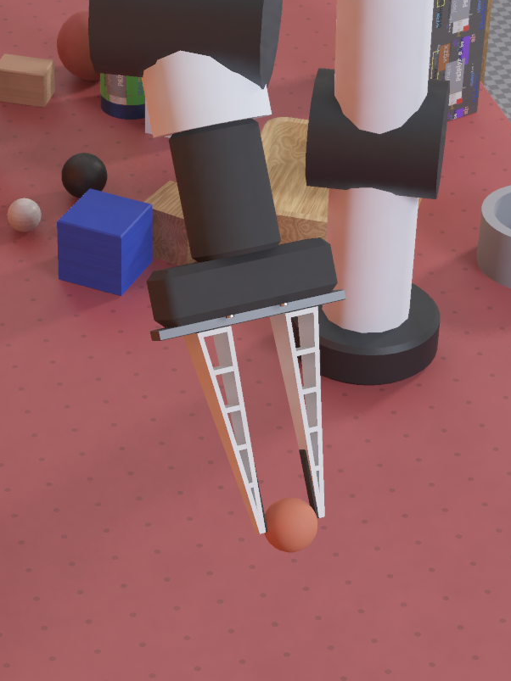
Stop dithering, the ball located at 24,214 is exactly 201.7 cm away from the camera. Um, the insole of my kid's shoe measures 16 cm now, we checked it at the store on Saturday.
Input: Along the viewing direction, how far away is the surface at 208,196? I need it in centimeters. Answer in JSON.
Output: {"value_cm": 134}
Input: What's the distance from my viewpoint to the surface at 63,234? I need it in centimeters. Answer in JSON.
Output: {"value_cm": 194}
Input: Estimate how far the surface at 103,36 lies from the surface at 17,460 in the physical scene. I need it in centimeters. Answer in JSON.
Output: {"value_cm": 52}
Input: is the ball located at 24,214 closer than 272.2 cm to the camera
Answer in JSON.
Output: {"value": true}
